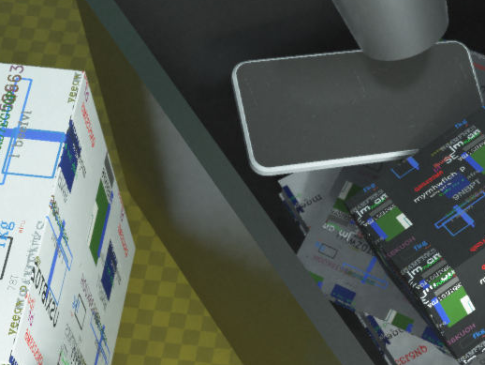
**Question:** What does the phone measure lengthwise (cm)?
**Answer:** around 14.4 cm

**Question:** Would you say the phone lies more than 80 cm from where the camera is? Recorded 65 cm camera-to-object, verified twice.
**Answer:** no

